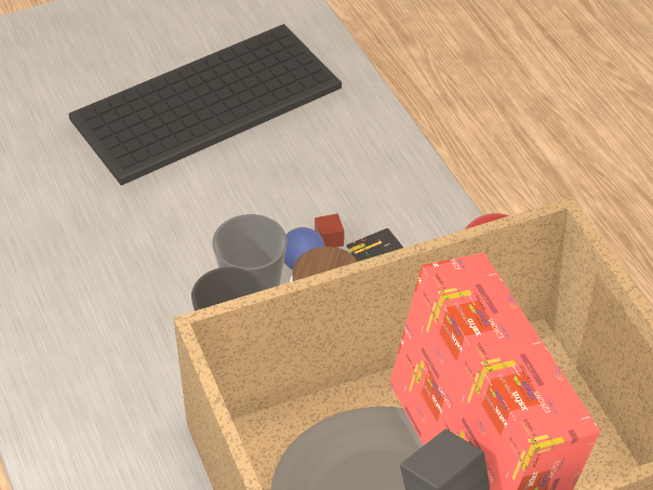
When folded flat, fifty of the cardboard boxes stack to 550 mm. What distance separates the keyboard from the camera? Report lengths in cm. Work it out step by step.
Real size ≈ 30.0 cm
Endpoints: (93, 150), (313, 53)
Apparent size = sqrt((313 - 93)^2 + (150 - 53)^2) = 240 px
Focal length ≈ 1360 px
Distance from the camera = focal length * real size / apparent size = 1360 * 30.0 / 240 = 170.0 cm
